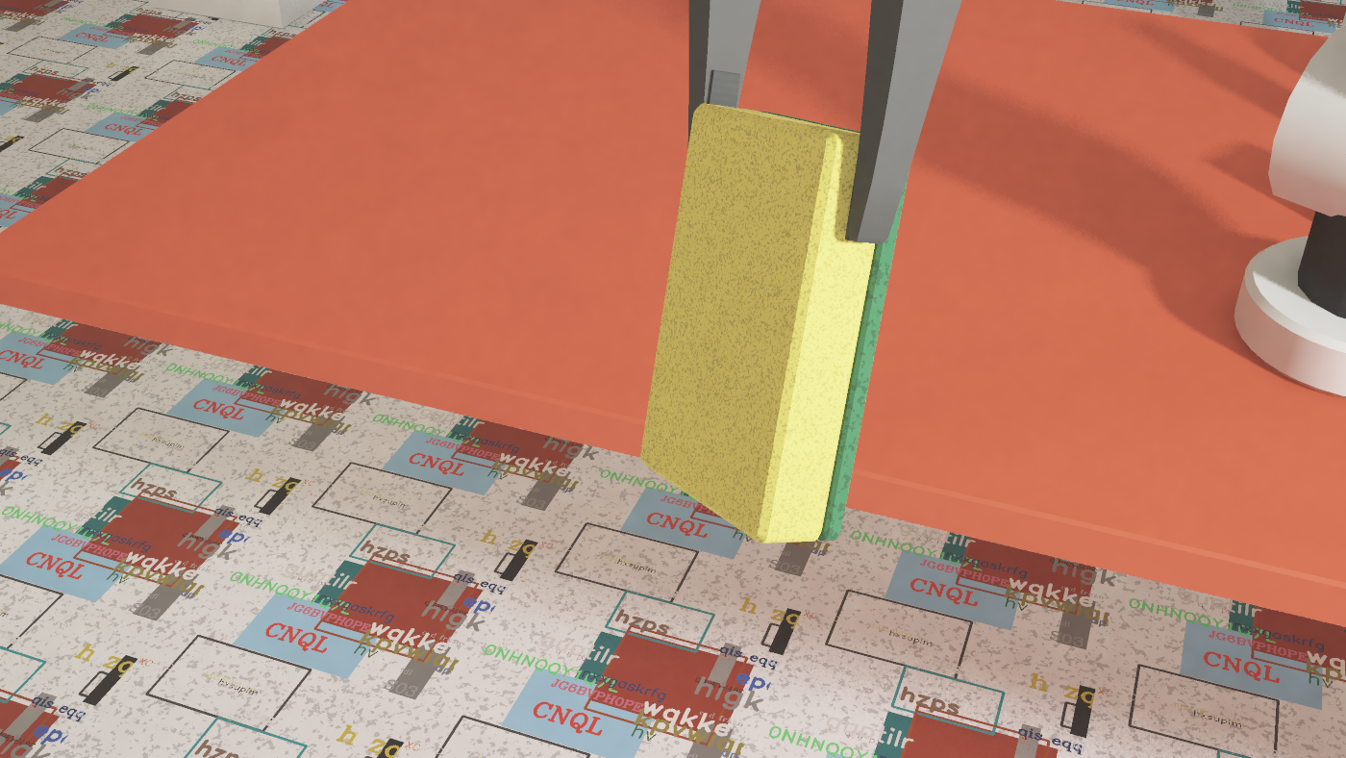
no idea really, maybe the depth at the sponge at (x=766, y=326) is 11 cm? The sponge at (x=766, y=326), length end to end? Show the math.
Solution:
Depth ≈ 40.2 cm
Edges: (729, 521), (805, 120)
Size in pixels = √((805 - 729)² + (521 - 120)²) = 408 px
Focal length ≈ 1470 px
Physical size = depth × size in pixels / focal length = 40.2 × 408 / 1470 = 11.2 cm
